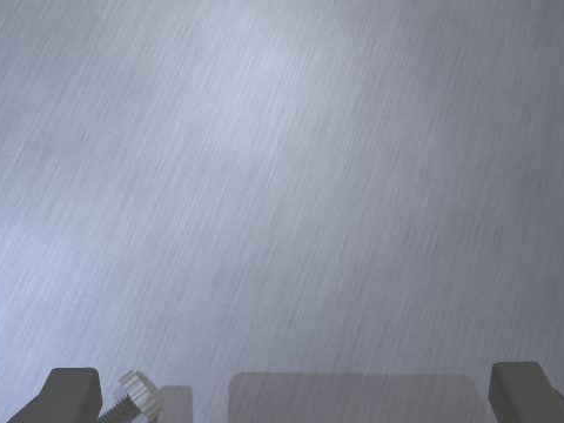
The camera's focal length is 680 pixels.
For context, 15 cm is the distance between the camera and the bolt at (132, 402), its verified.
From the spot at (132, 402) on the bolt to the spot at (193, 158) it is 6.1 cm.
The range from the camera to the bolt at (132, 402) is 15 cm.
